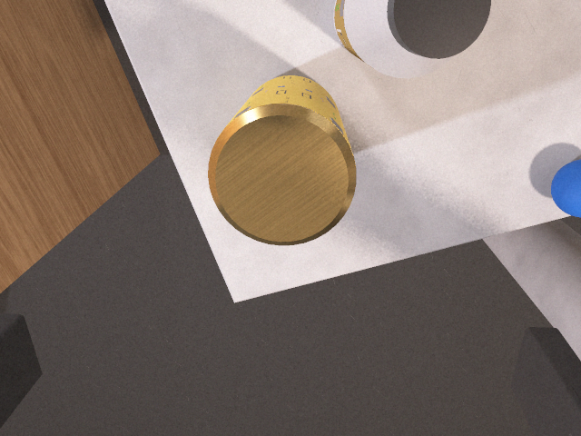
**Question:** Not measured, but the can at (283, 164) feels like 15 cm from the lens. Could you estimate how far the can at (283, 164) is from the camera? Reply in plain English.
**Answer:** Looks like 19.5 cm.

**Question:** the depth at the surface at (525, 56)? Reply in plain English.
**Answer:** Estimated at 28.6 cm.

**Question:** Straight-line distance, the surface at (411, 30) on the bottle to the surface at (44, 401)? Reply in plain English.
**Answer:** approx 181.2 cm

